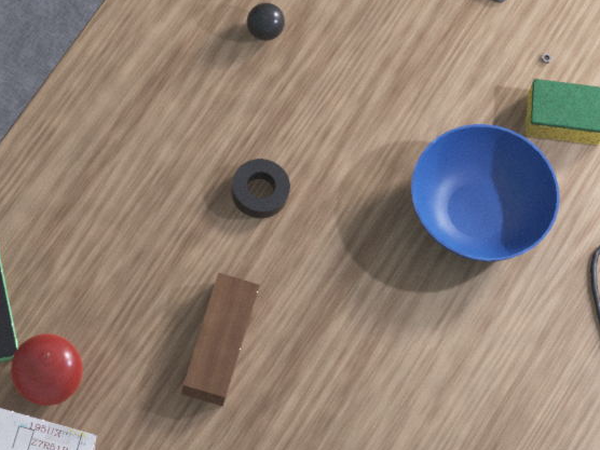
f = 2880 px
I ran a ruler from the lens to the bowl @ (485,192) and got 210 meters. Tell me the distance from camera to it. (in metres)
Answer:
About 3.23 meters, going by the photo. Is 210 meters a typo?
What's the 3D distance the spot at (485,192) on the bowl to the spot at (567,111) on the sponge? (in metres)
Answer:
Approx. 0.13 meters
